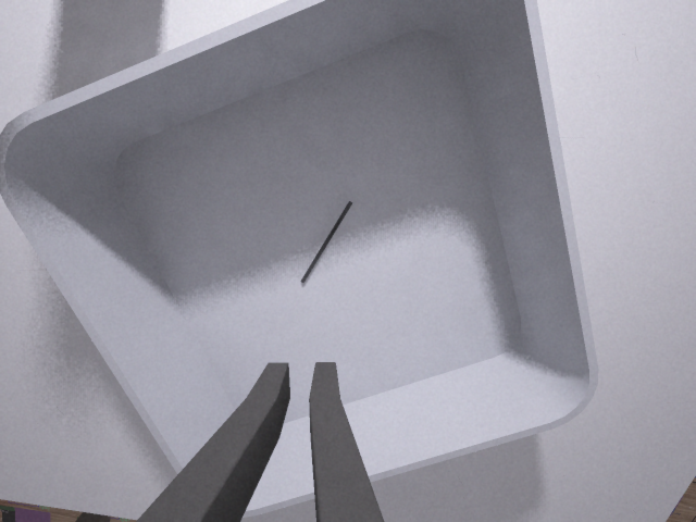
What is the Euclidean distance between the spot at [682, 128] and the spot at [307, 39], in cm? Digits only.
27
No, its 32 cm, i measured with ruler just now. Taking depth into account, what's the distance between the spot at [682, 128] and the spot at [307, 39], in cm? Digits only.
32
